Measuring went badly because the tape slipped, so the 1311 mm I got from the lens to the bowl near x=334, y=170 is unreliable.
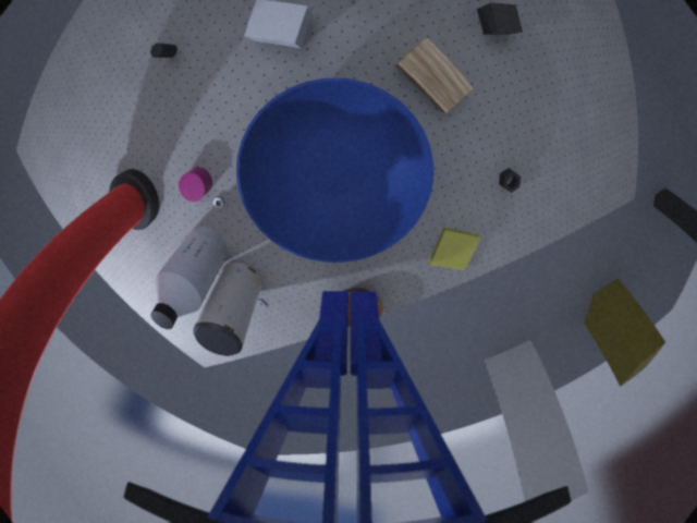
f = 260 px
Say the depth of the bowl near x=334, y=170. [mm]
281 mm

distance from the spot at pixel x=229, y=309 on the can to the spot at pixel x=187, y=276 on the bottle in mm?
64 mm

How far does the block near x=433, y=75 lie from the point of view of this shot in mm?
201 mm

